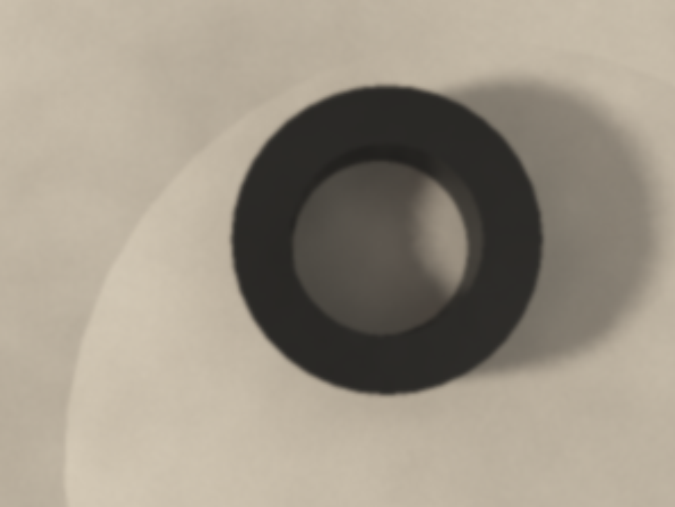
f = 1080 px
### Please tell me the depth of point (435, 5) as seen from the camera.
20.1 cm

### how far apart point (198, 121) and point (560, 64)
6.7 cm

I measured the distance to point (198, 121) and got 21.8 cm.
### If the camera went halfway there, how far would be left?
10.9 cm

